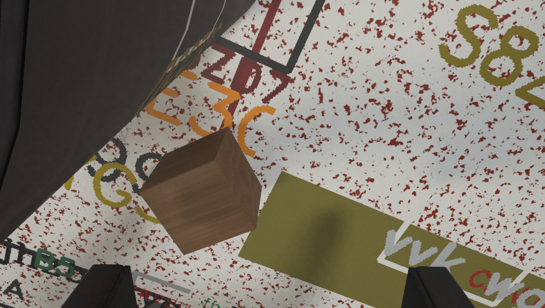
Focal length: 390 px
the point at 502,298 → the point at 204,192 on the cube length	15.2cm.
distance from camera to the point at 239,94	14.6cm.
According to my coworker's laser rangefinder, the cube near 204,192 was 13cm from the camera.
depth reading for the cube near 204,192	13cm.
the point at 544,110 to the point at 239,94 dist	11.3cm.
